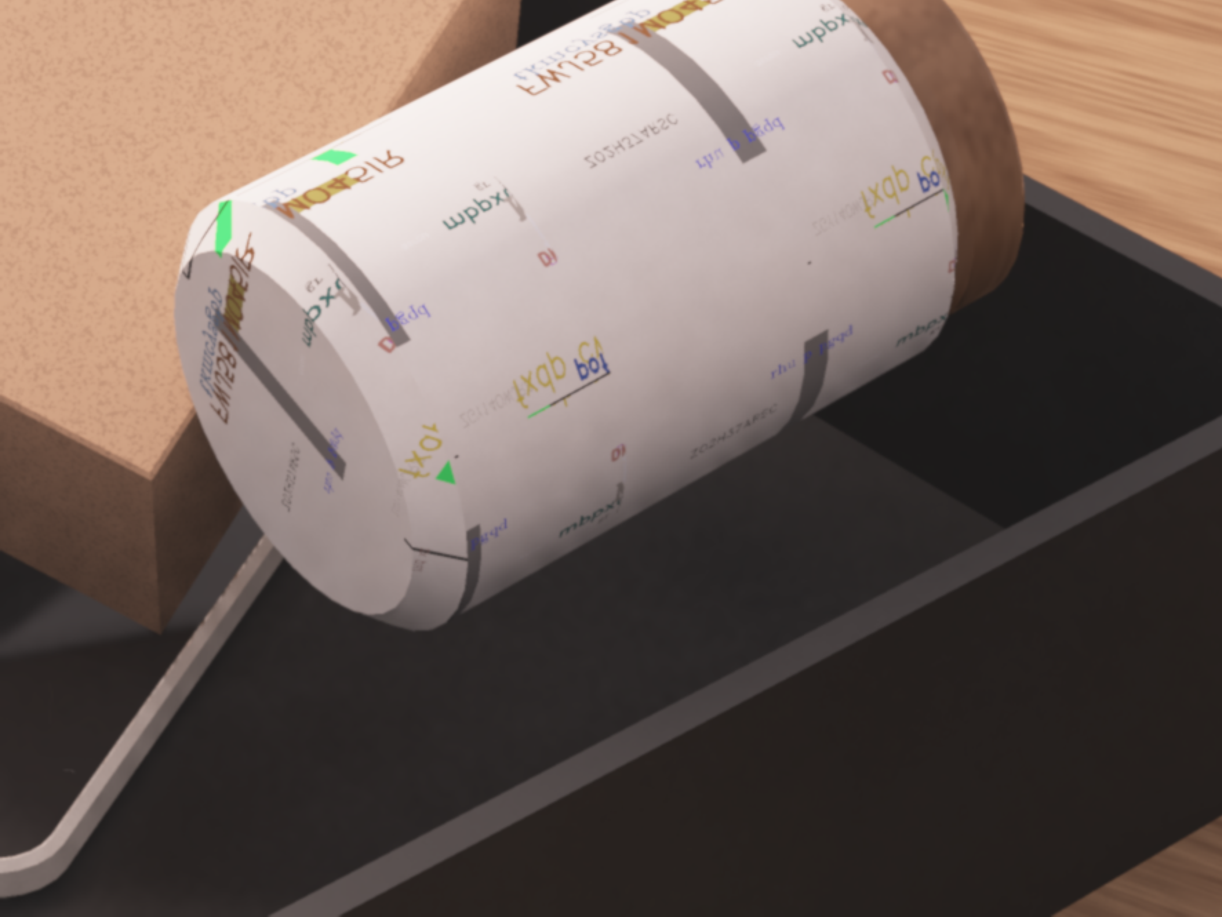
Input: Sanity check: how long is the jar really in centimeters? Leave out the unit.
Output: 14.1
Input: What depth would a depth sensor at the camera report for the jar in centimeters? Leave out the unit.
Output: 76.3
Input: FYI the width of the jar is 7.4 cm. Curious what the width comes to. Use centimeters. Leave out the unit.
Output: 7.4
